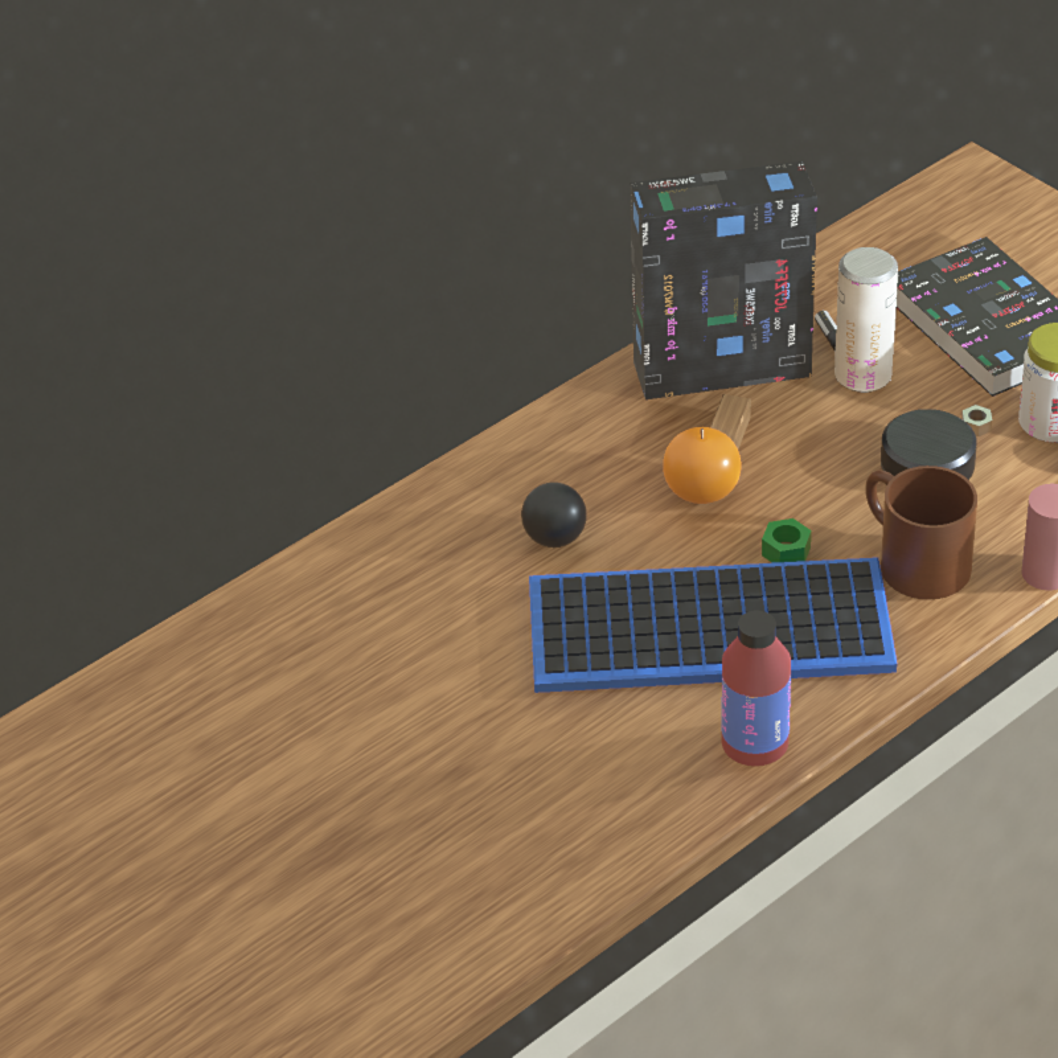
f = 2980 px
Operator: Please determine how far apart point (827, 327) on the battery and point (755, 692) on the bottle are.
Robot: 0.56 m
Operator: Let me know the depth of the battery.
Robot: 2.81 m
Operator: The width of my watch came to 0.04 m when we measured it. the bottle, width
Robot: 0.05 m
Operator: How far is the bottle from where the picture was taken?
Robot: 2.35 m
